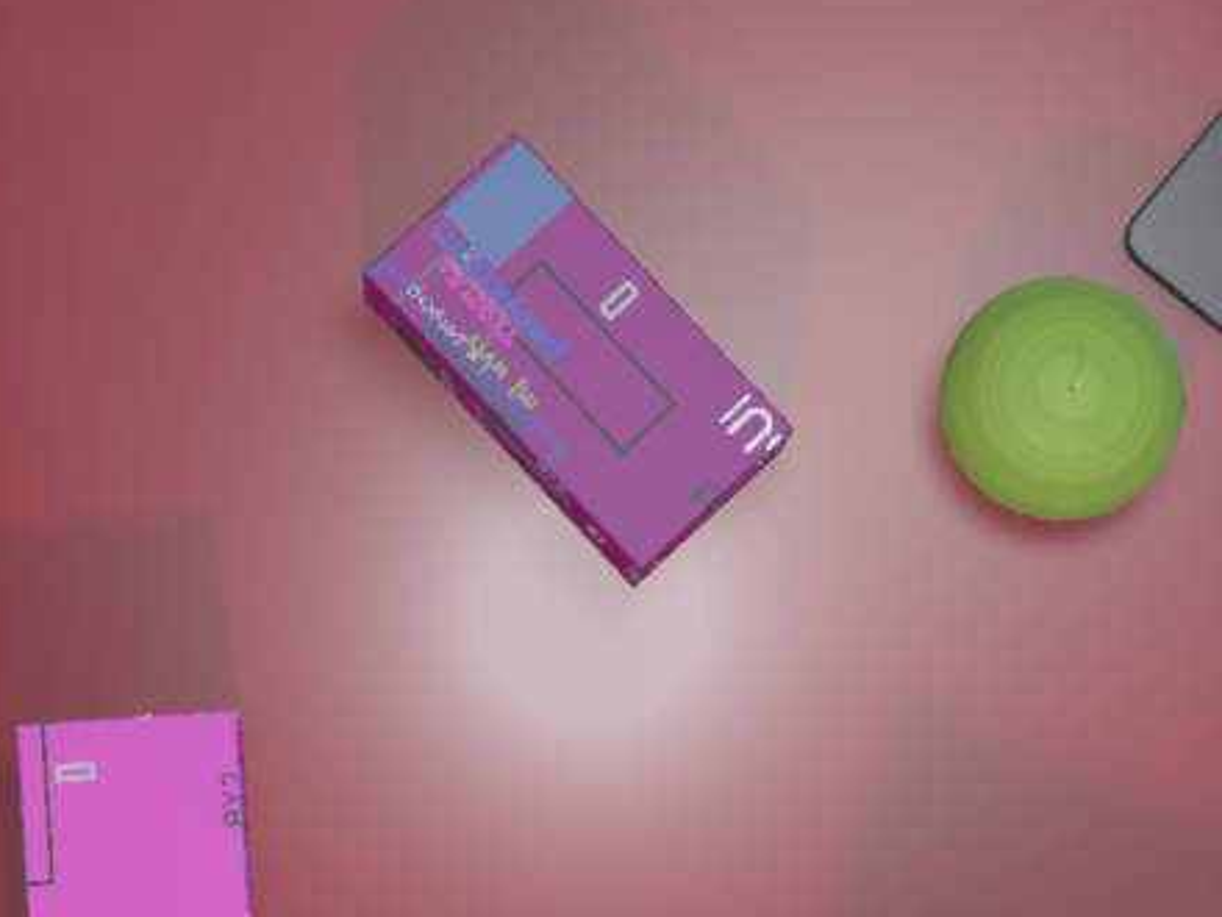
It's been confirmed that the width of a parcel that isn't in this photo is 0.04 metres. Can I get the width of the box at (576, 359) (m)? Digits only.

0.07

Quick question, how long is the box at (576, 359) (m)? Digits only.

0.13

